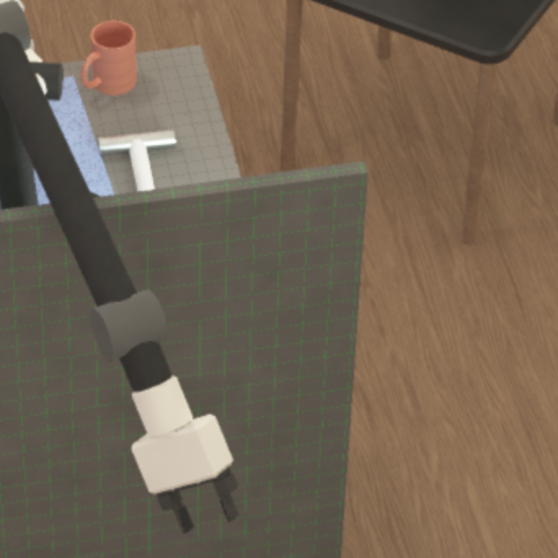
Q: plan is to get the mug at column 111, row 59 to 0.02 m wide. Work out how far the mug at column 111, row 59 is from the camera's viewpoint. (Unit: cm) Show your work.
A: True size ≈ 7.2 cm
Edges: (87, 57), (134, 57)
Size in the image = 134 - 87 = 47 px
Focal length ≈ 2720 px
Distance = focal length * true size / size in the image = 2720 * 7.2 / 47 = 416.7 cm
